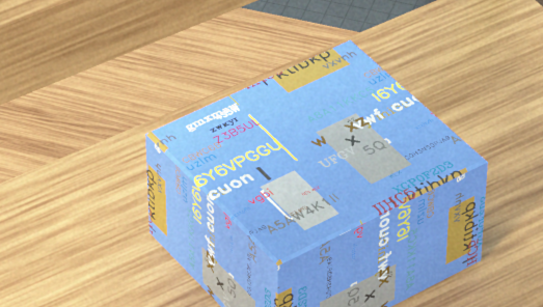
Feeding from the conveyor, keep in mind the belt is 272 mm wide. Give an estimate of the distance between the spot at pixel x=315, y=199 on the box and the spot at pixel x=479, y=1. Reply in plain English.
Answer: They're about 137 mm apart.
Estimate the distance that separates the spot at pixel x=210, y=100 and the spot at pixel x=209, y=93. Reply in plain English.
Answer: roughly 334 mm
